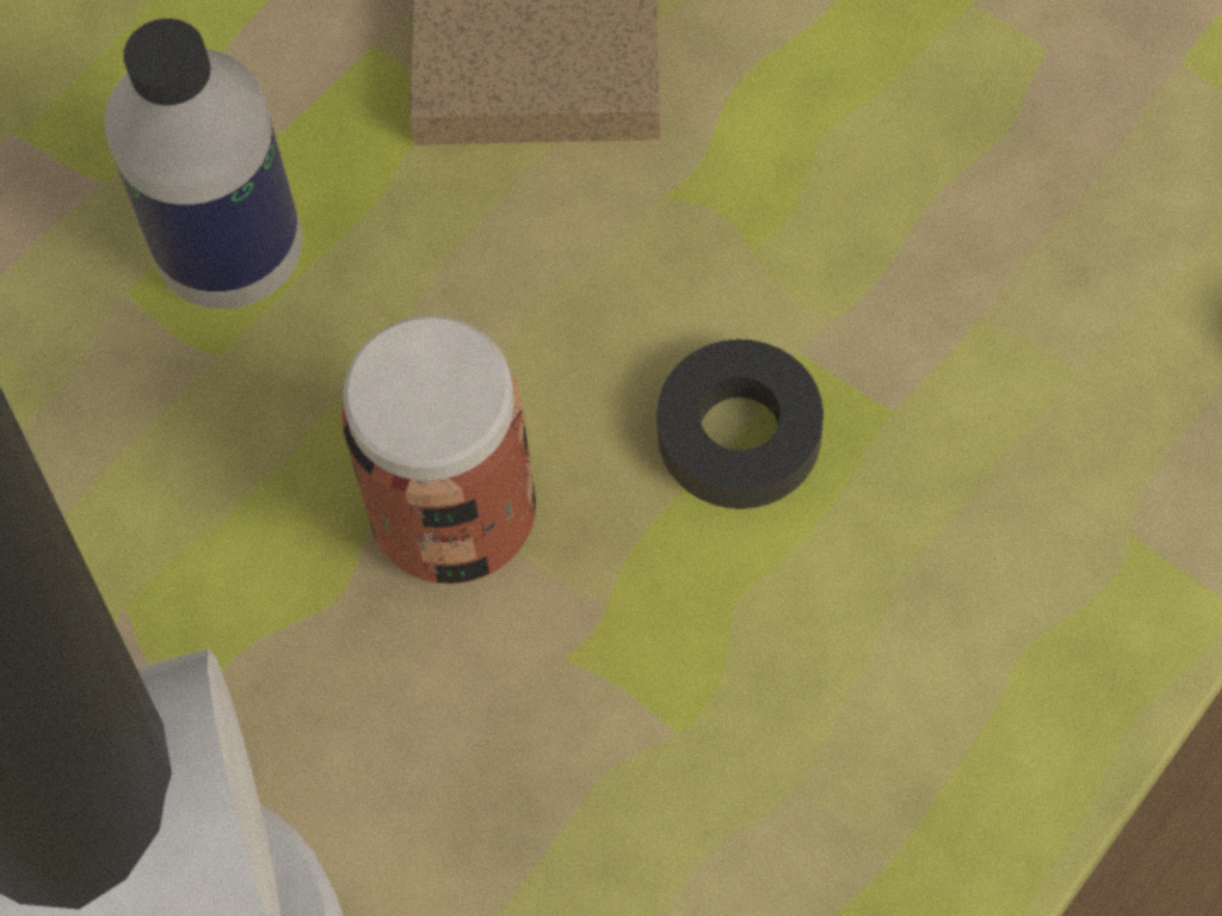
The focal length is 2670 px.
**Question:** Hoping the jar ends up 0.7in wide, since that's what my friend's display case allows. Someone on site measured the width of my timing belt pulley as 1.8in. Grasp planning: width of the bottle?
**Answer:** 2.3in

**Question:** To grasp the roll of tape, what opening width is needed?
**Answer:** 2.6in

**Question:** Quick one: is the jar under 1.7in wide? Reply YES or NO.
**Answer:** NO

